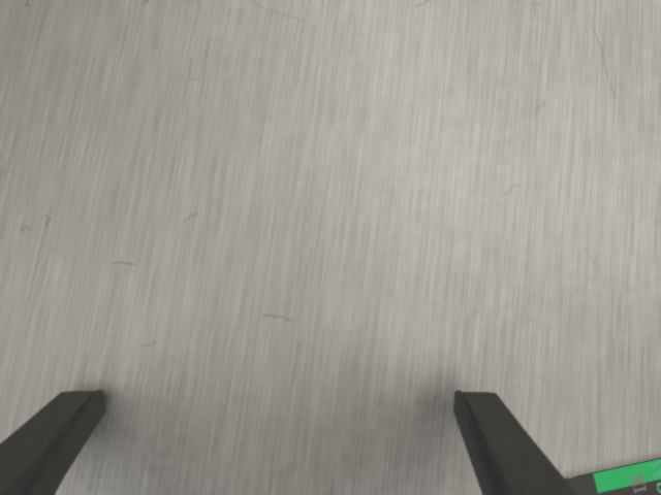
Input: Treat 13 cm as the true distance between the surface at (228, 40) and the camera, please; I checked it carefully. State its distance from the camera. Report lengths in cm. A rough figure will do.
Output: 13 cm
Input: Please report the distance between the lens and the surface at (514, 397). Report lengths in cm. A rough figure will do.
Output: 12 cm
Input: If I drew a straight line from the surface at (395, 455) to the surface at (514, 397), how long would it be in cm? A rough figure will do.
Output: 3 cm
